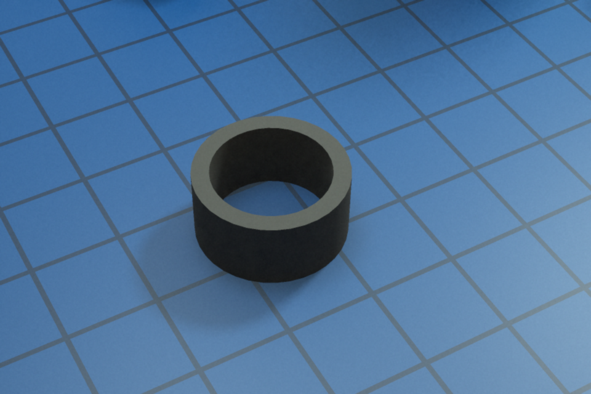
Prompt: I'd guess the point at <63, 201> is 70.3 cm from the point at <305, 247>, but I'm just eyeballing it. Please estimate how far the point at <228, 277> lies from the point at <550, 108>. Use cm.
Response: 27.2

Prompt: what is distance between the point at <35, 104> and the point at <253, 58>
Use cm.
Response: 16.2

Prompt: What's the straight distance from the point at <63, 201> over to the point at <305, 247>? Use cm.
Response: 17

